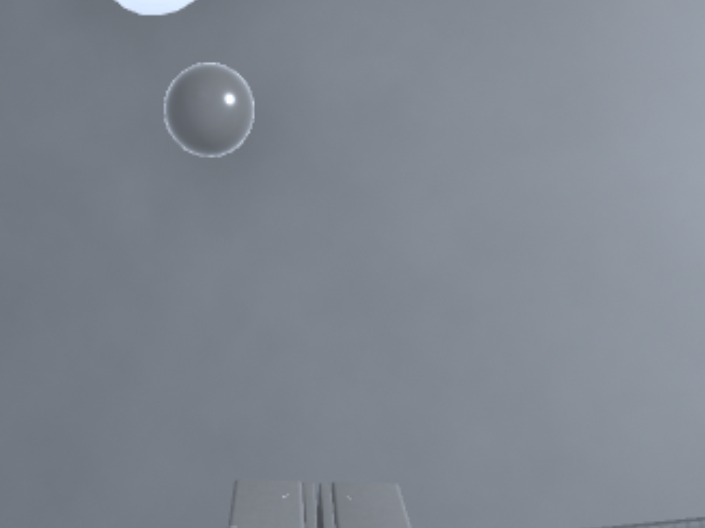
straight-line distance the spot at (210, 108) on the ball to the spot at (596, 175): 180 millimeters
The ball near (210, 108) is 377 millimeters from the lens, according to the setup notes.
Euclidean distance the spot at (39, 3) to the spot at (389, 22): 181 millimeters
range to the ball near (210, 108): 377 millimeters
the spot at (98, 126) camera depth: 421 millimeters
